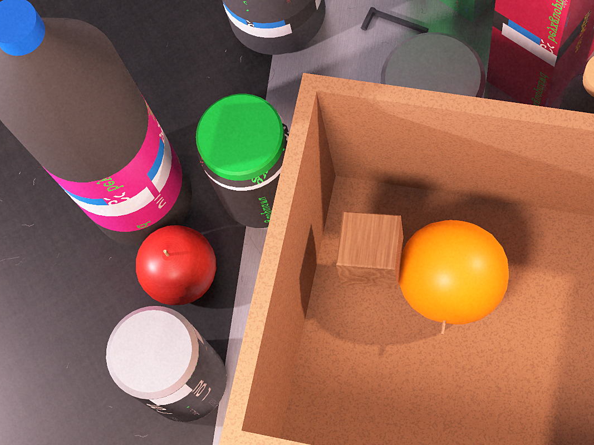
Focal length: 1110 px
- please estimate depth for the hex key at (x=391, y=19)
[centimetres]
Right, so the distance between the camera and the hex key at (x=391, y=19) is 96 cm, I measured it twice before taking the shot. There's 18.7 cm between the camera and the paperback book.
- 96 cm
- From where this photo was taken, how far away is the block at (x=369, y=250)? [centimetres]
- 80 cm
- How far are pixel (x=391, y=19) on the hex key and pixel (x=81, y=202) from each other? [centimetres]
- 31.9 cm
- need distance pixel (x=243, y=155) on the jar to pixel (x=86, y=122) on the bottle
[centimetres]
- 14 cm
